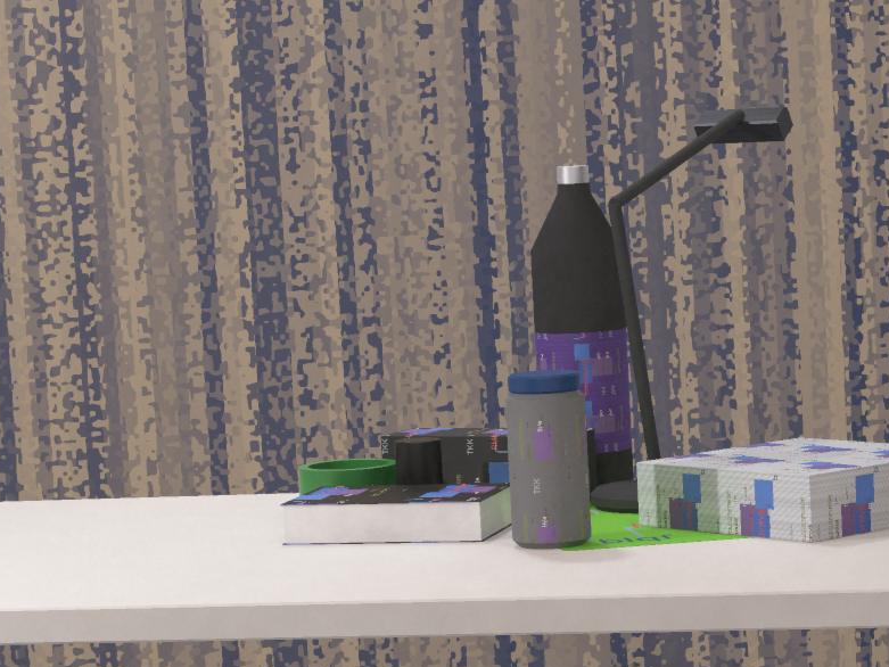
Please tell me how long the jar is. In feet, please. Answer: 0.5 feet
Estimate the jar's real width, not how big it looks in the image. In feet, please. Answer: 0.2 feet
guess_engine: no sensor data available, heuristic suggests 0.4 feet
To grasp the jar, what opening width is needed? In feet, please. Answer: 0.2 feet
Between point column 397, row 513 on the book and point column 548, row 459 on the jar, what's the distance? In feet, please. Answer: 0.6 feet
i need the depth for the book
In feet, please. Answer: 9.8 feet
